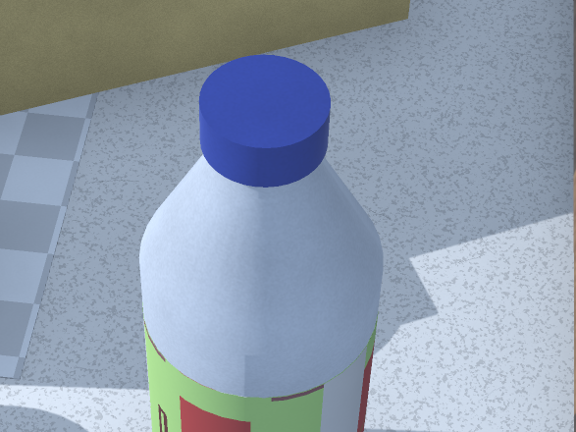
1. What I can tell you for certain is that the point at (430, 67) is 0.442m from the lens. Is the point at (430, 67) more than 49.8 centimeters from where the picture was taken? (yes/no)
No
